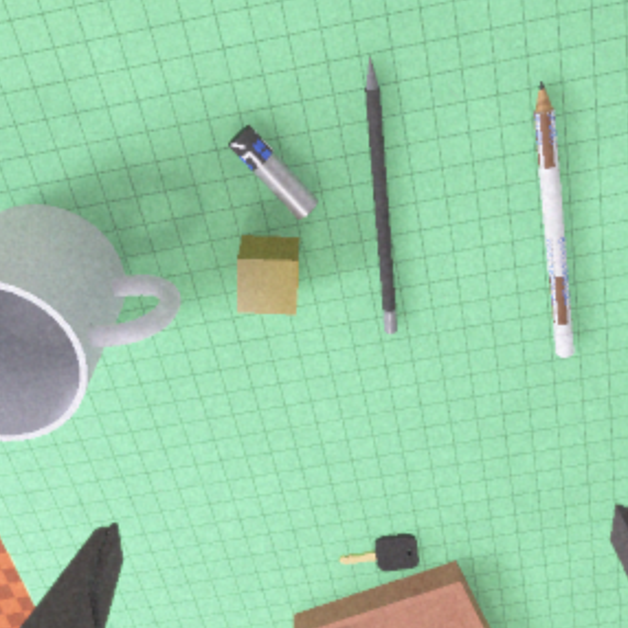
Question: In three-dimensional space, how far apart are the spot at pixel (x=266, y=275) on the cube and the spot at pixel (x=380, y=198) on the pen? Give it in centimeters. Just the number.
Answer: 6.8

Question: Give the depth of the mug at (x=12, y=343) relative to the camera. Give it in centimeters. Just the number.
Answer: 47.1

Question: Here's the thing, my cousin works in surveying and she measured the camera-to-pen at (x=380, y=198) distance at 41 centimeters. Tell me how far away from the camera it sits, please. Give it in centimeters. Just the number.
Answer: 41

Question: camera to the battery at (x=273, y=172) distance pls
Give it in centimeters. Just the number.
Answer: 39.8

